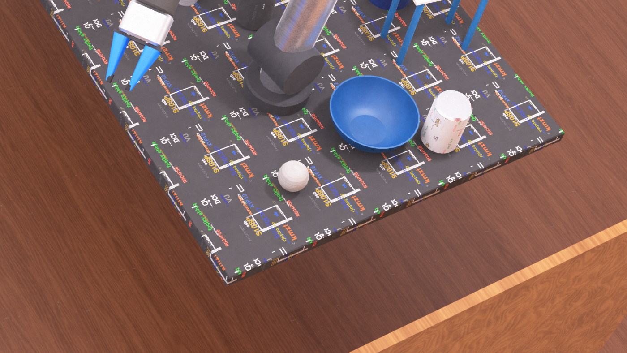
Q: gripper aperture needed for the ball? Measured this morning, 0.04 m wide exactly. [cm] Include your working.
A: Actual size = 4.0 cm (your figure)
So the width is 4.0 cm.
